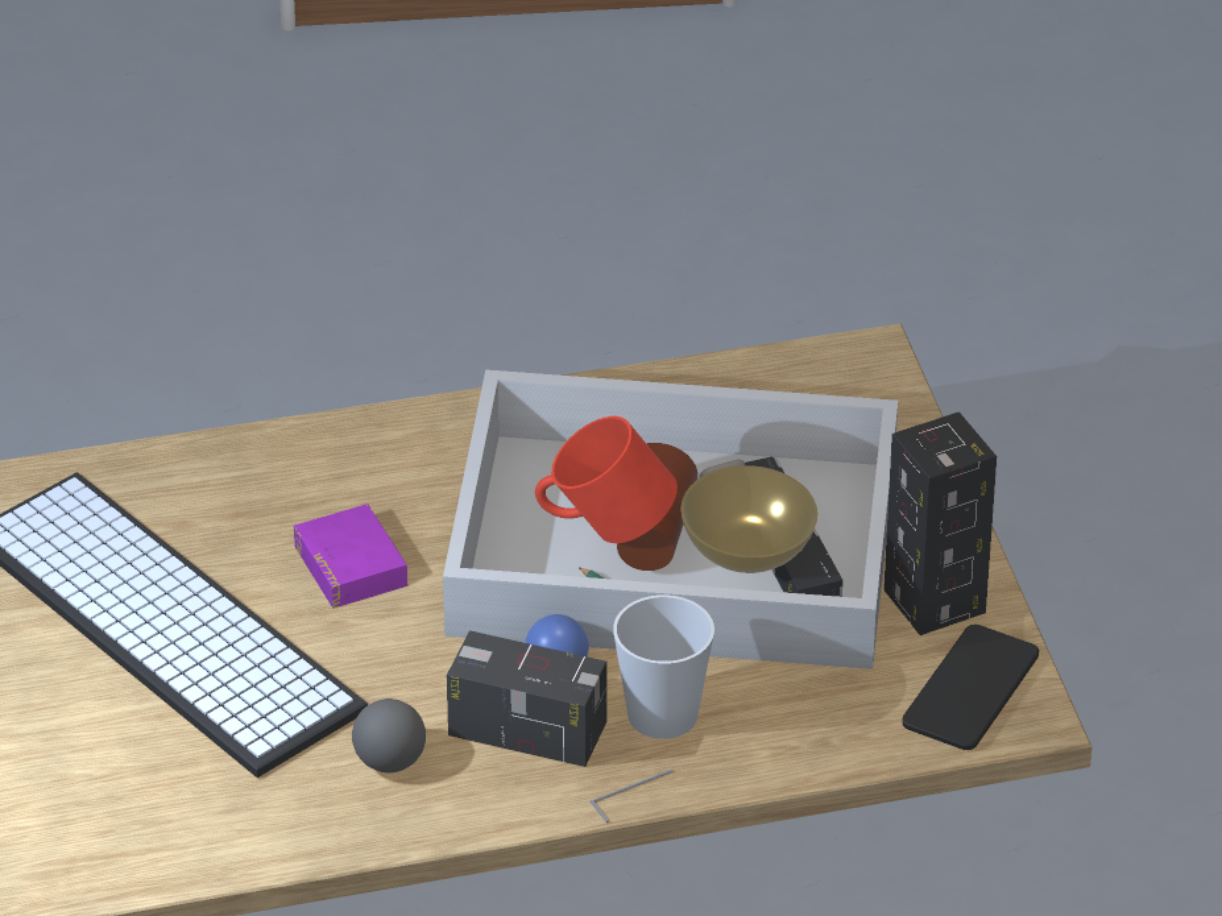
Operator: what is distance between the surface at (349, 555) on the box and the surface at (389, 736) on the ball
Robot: About 0.28 m
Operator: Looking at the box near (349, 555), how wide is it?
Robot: About 0.08 m
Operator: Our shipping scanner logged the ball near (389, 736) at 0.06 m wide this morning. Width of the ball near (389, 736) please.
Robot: 0.06 m
